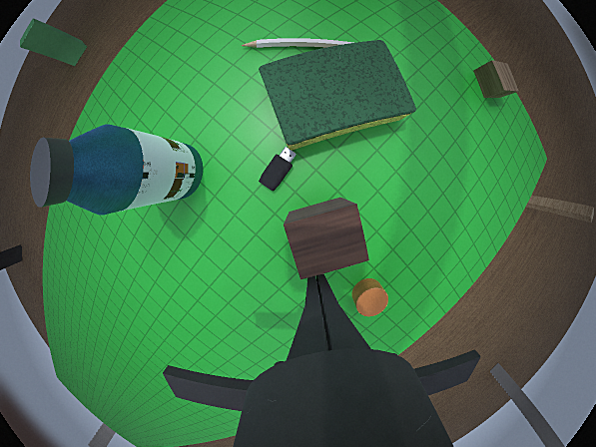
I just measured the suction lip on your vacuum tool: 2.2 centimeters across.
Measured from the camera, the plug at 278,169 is 15.9 centimeters away.
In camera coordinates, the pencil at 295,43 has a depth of 14 centimeters.
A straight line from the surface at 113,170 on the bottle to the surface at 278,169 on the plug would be 11.3 centimeters long.
